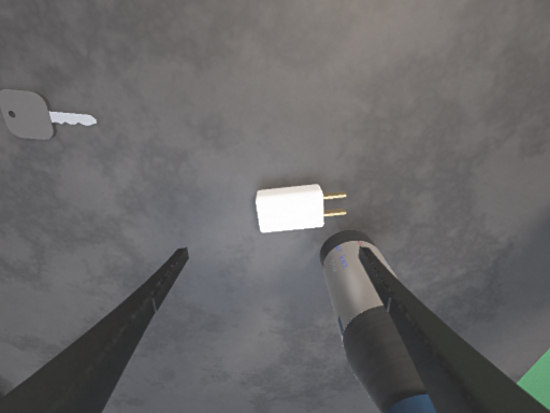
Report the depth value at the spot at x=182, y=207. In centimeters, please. Roughly 17.9 cm.
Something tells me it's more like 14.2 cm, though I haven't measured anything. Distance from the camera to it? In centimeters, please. About 17.9 cm from the camera.
